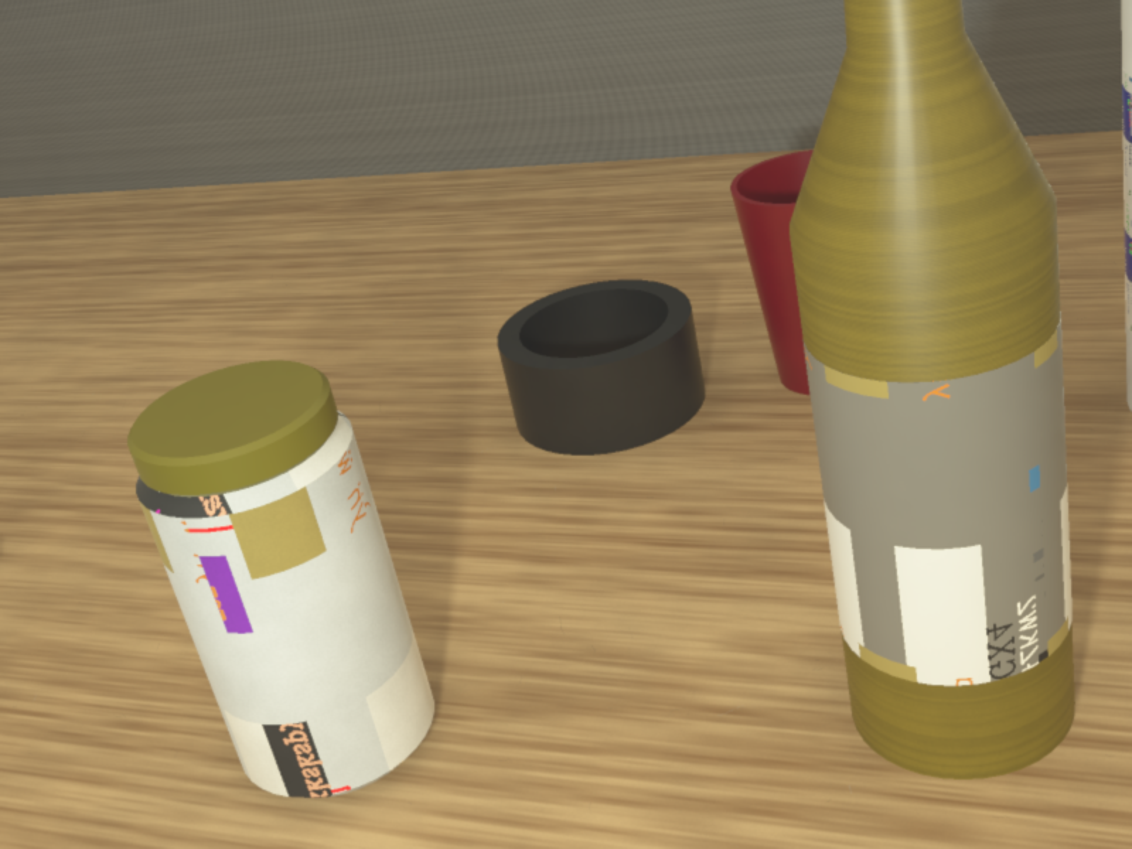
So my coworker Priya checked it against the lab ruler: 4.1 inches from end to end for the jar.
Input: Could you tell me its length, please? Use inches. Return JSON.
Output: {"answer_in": 4.1}
